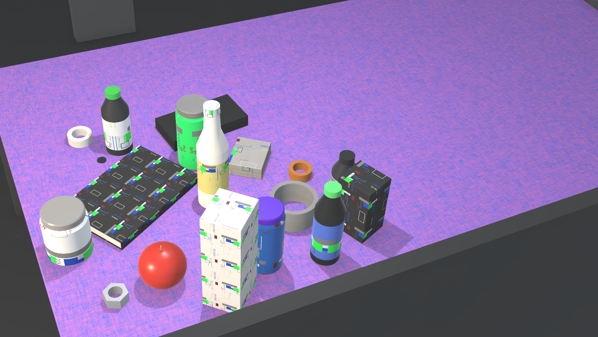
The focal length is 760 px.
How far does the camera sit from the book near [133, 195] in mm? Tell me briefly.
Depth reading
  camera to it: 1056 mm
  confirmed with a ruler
1056 millimetres.
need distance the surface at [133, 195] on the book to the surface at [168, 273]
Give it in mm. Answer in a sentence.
I get 177 millimetres.
